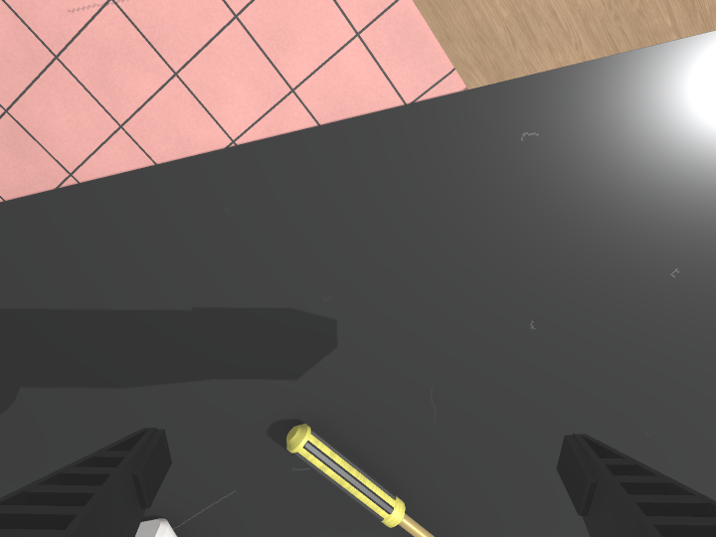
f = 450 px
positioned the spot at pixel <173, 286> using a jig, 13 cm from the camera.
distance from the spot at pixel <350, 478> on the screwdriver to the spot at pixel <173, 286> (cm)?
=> about 8.2 cm
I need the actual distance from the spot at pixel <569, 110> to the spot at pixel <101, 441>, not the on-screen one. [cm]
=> about 17.5 cm
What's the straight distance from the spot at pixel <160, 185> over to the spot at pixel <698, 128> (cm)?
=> about 13.6 cm
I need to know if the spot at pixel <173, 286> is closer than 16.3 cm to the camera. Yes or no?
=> yes
